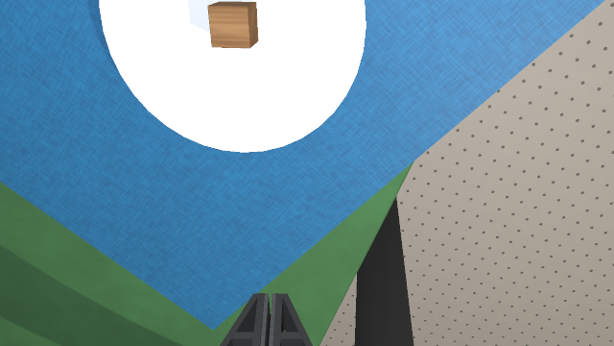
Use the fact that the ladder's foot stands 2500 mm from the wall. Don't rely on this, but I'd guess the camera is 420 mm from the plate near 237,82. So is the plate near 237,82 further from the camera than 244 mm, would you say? yes
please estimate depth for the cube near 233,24 It's 325 mm away.
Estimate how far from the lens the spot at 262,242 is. 458 mm, roughly.
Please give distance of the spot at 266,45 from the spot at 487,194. ~1104 mm
